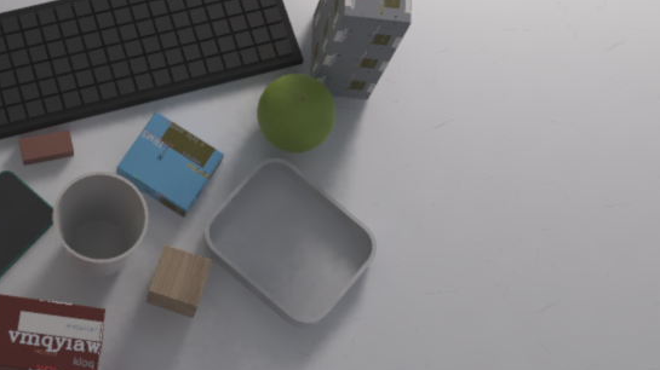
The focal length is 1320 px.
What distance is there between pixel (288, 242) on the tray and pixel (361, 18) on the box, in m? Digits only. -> 0.25
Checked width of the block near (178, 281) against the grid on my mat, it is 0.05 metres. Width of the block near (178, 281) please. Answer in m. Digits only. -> 0.05
